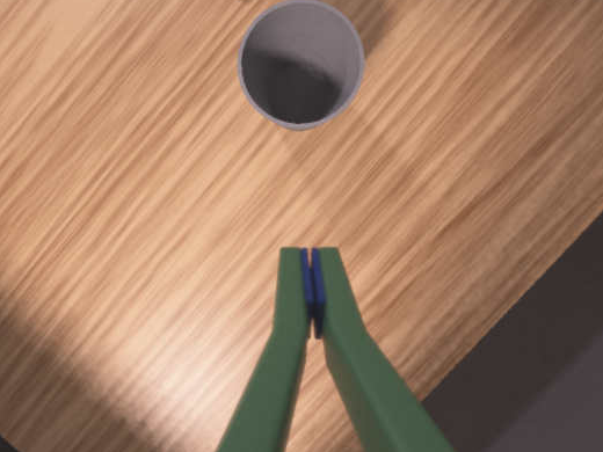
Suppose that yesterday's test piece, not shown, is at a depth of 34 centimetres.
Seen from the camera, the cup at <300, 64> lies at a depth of 37.5 centimetres.
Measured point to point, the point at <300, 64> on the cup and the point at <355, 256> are 18.4 centimetres apart.
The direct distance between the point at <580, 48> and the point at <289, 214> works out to 30 centimetres.
